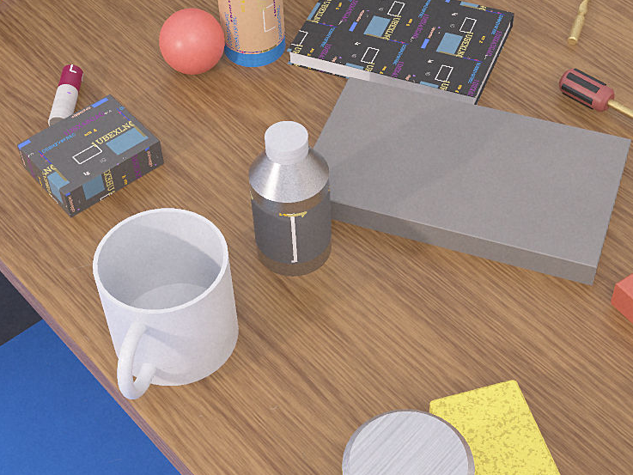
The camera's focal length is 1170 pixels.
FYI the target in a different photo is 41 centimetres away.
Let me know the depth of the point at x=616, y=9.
106.4 centimetres
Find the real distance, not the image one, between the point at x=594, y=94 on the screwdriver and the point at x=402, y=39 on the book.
17.5 centimetres
